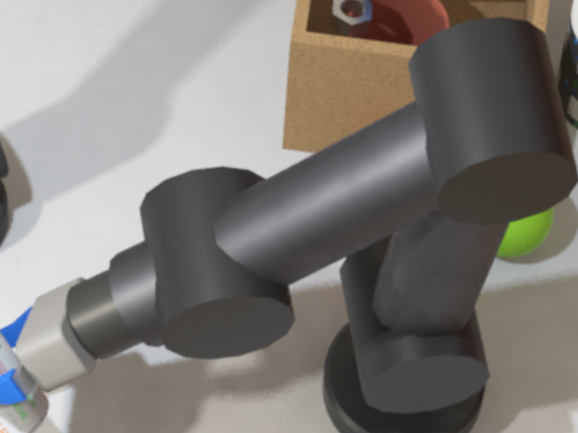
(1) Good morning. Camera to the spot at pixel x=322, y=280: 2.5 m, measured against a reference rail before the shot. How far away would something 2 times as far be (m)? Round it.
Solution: That comes to 5 m.
